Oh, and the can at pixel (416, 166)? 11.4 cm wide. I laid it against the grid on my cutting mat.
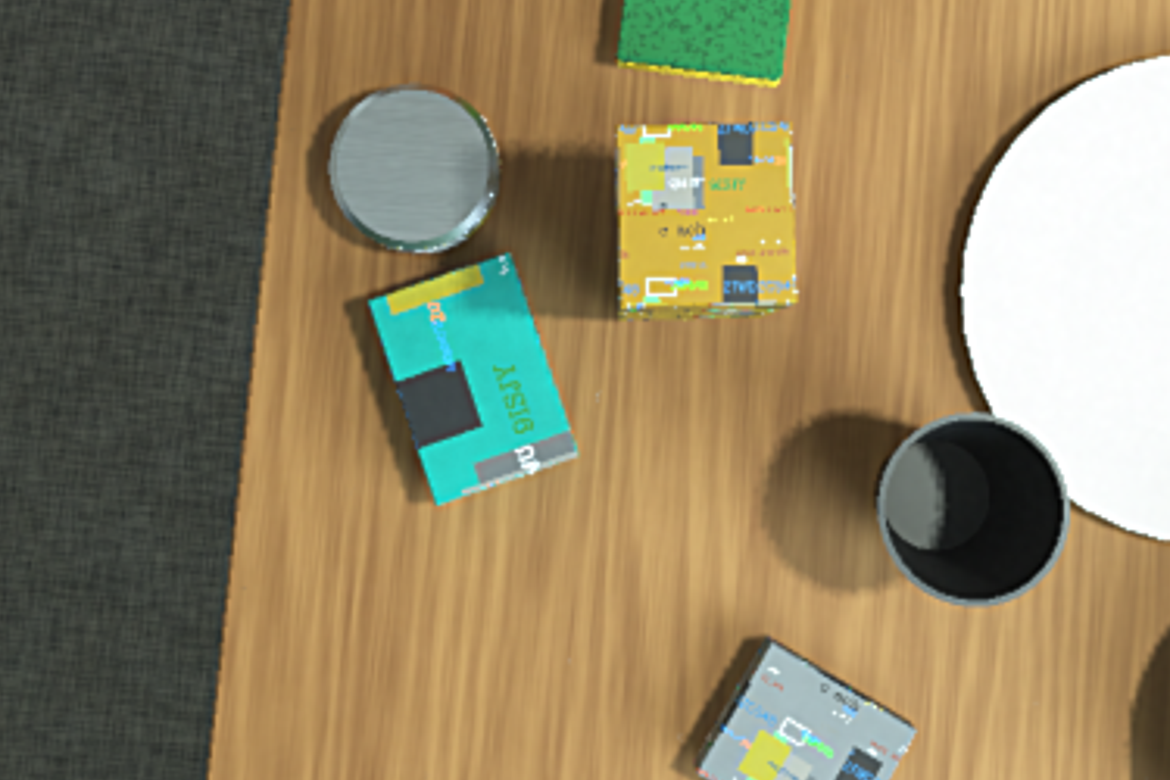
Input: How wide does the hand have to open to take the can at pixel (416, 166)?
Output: 11.4 cm.
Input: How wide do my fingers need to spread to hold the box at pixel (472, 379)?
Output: 9.8 cm.
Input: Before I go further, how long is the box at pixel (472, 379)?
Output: 14.2 cm.
